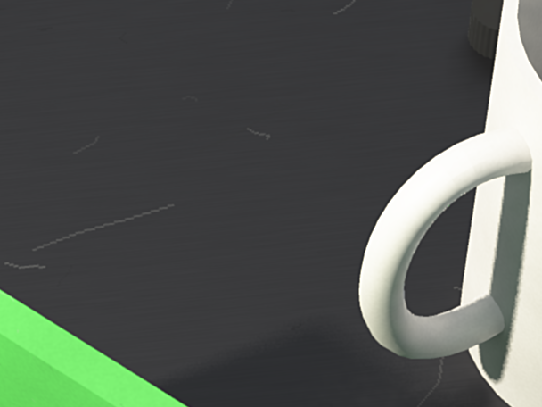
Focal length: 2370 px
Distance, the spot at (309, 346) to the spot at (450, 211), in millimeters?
56 millimeters
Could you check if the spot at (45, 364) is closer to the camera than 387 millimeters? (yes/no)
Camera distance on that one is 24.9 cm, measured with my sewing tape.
yes
